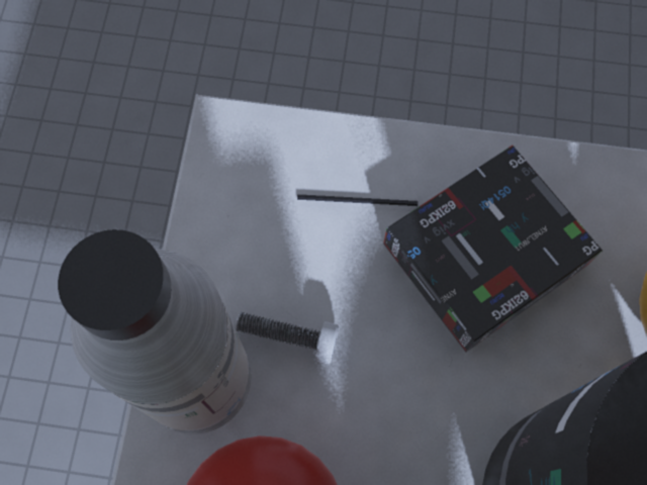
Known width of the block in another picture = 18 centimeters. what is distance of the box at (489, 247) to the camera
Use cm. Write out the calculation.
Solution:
Physical span ≈ 7.9 cm
Edge pixels: (421, 293), (556, 197)
Span in the image = √((556 - 421)² + (293 - 197)²) = 166 px
Focal length ≈ 810 px
Distance = focal length · physical span / span in the image = 810 · 7.9 / 166 = 38.5 cm
